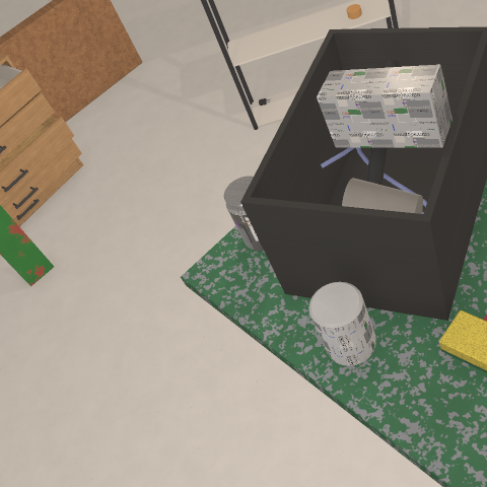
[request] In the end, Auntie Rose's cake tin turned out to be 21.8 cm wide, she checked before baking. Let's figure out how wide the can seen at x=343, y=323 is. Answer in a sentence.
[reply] The true width of the can seen at x=343, y=323 is 6.9 cm.
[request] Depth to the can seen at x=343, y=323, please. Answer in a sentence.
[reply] The camera sees the can seen at x=343, y=323 at a depth of 90 cm.
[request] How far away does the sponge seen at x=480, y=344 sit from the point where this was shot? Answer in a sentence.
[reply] The distance between the lens and the sponge seen at x=480, y=344 is 91.8 cm.
